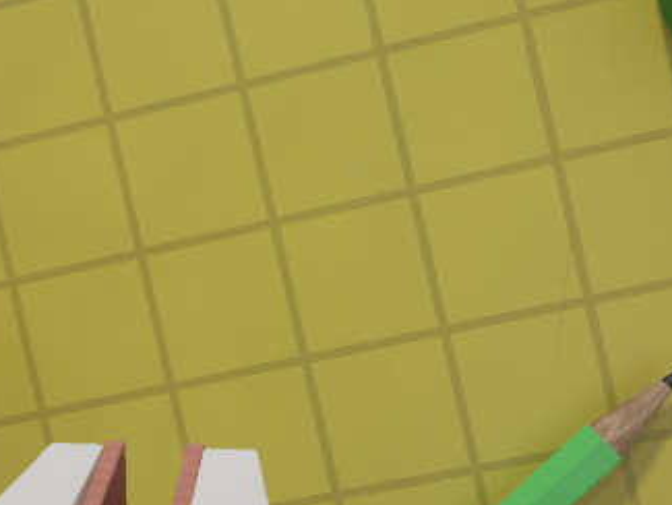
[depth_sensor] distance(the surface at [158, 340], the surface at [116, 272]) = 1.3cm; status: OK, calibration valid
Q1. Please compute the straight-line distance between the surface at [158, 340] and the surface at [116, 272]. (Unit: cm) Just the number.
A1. 1.3

